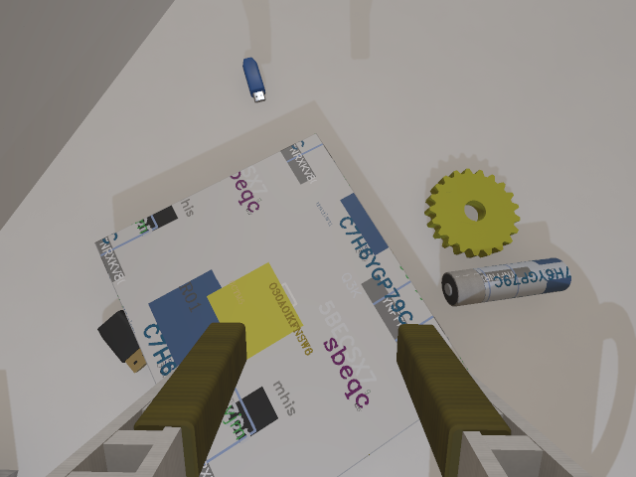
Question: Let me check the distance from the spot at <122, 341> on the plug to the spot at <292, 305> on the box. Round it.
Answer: It comes to 0.1 m.

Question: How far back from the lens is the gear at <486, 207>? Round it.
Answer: I'd estimate 0.2 m.

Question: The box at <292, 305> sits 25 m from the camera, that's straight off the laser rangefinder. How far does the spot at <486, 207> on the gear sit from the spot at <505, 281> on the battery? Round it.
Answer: They're about 0.05 m apart.

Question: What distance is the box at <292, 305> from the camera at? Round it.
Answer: Roughly 0.17 m. The 25 m figure must have the wrong number or unit.

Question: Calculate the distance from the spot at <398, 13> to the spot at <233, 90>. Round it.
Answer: About 0.15 m.

